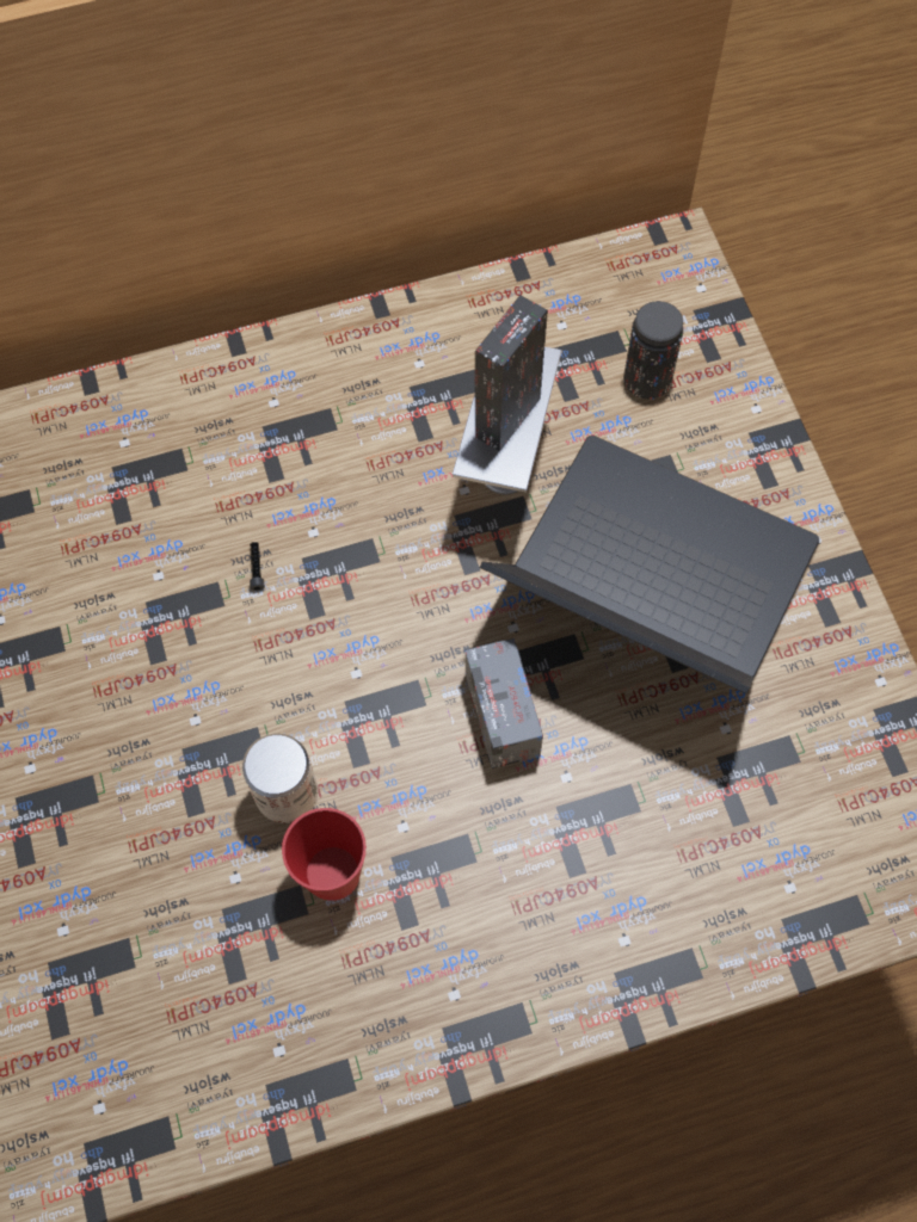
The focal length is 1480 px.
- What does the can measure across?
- around 0.2 ft
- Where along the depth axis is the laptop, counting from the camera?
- around 6 ft
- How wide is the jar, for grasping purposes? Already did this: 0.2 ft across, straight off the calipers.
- 0.2 ft
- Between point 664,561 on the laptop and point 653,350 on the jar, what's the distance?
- around 0.9 ft
